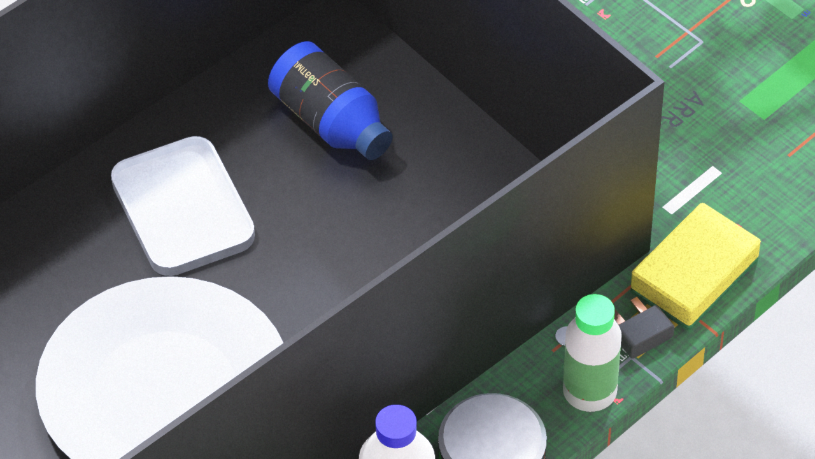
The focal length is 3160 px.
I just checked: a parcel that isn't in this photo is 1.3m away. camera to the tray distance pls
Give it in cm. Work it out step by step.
Actual span ≈ 9.3 cm
Endpoints: (134, 229), (231, 182)
Apparent span = sqrt((231 - 134)^2 + (229 - 182)^2) = 108 px
Distance = focal length * actual span / apparent span = 3160 * 9.3 / 108 = 272.1 cm
